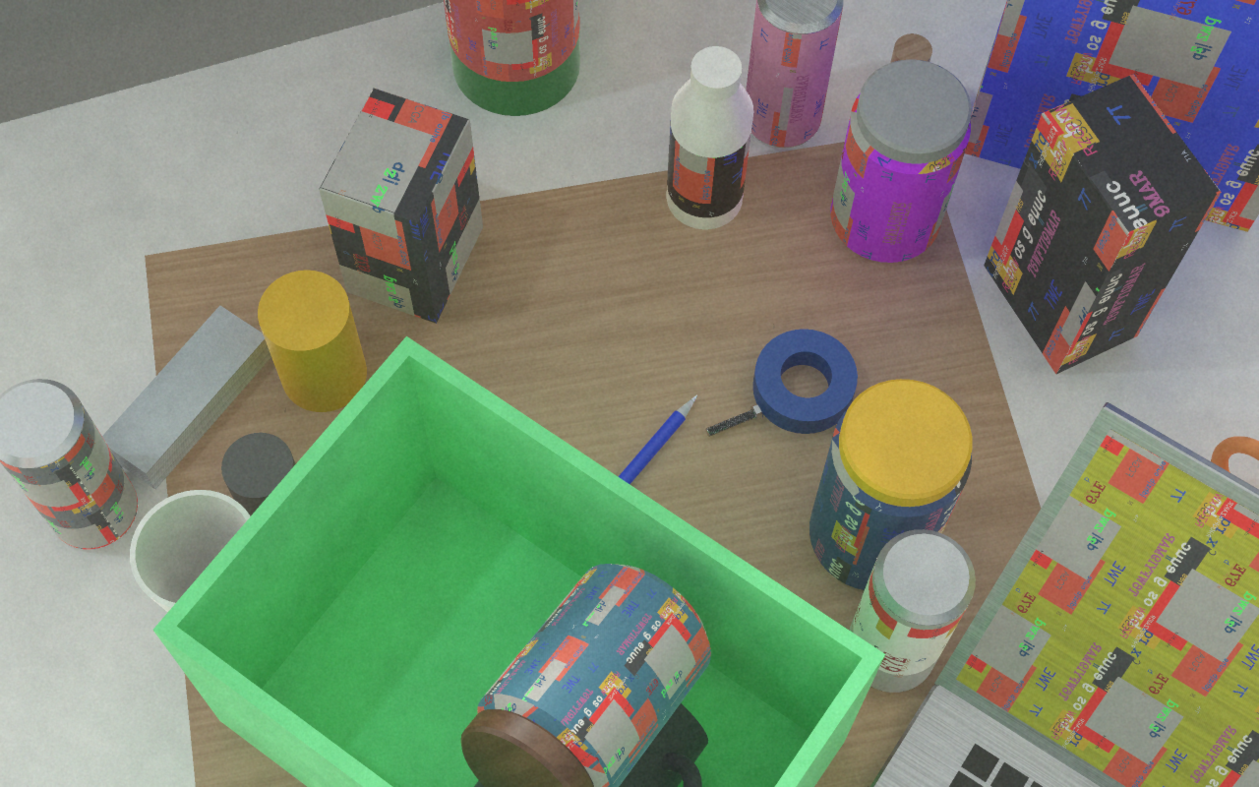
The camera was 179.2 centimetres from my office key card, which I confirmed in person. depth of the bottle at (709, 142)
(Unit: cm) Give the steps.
True size ≈ 4.9 cm
Endpoints: (670, 135), (750, 140)
Size in pixels = √((750 − 670)² + (140 − 135)²) = 80 px
Focal length ≈ 1800 px
Depth = focal length × true size ÷ size in pixels = 1800 × 4.9 ÷ 80 = 110.2 cm
